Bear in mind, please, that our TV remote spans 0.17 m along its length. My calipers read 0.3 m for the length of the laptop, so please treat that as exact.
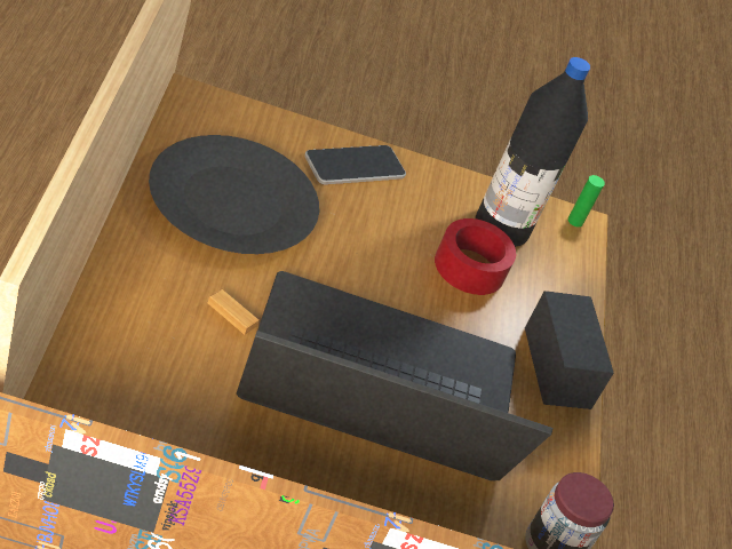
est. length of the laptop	0.3 m
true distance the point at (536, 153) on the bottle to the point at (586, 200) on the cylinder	0.2 m
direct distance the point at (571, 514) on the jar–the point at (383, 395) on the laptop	0.2 m
